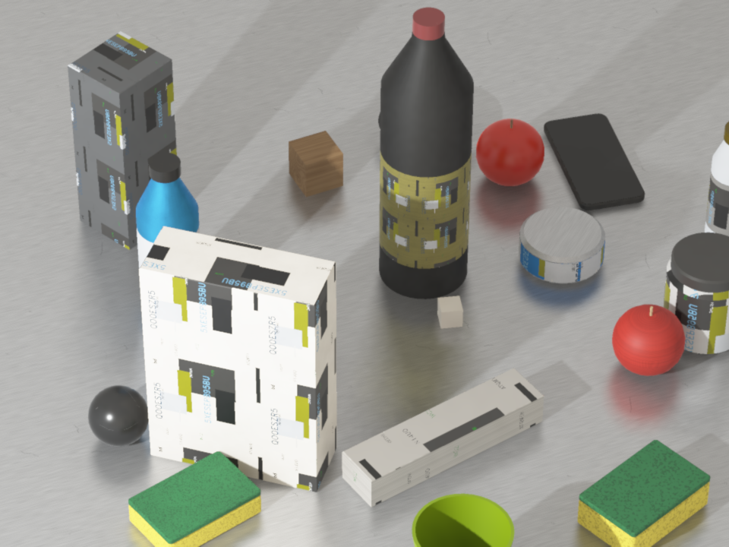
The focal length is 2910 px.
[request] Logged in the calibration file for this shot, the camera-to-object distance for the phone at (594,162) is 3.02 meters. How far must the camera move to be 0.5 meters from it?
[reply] 2.52 meters
